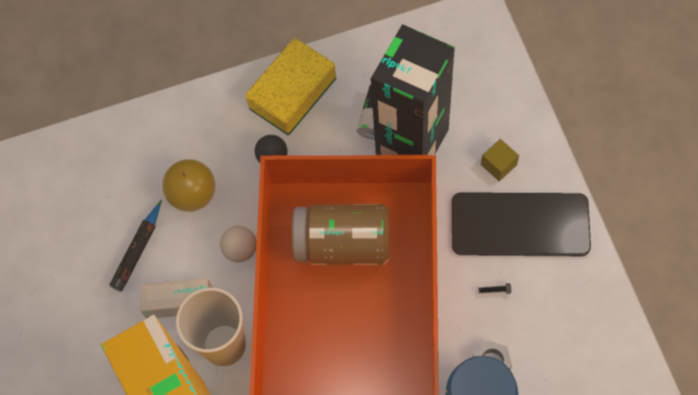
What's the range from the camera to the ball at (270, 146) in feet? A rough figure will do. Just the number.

5

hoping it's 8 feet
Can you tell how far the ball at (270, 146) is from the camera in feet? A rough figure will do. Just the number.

5

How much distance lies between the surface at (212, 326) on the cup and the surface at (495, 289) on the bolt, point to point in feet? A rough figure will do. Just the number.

1

